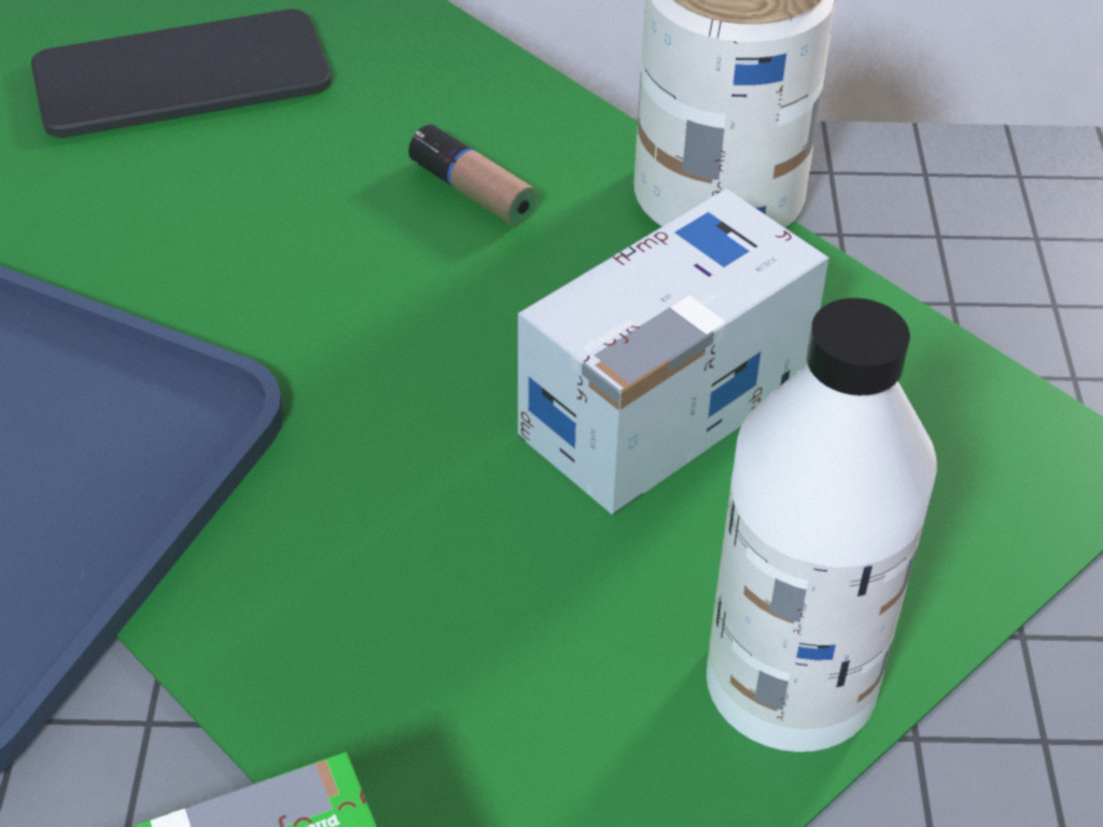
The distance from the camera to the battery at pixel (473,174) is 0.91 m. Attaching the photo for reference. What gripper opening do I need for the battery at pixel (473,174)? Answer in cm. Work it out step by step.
Depth ≈ 91.0 cm (given)
Edge pixels: (461, 192), (483, 156)
Span in the image = √((483 − 461)² + (192 − 156)²) = 42 px
Focal length ≈ 1730 px
True span = depth × span in the image / focal length = 91.0 × 42 / 1730 = 2.2 cm
